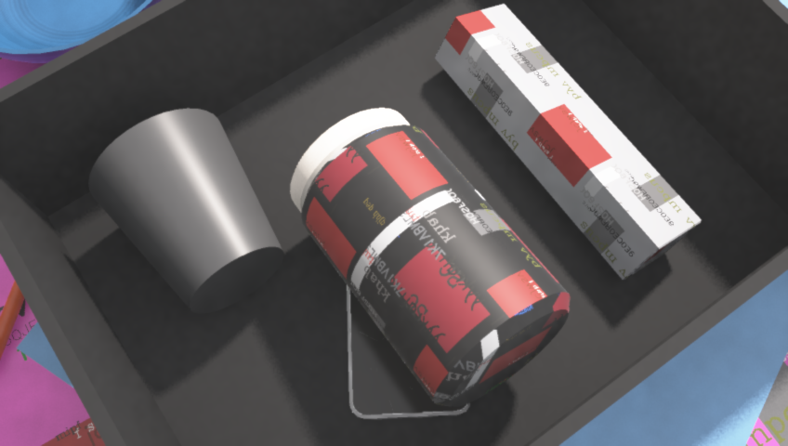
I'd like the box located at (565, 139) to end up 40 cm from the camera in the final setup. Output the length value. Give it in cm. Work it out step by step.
Depth: about 46.9 cm
Opposite edges: (457, 17), (664, 253)
Size in the image = sqrt((664 - 457)^2 + (253 - 17)^2) = 314 px
Focal length: about 780 px
True size = depth * size in the image / focal length = 46.9 * 314 / 780 = 18.9 cm
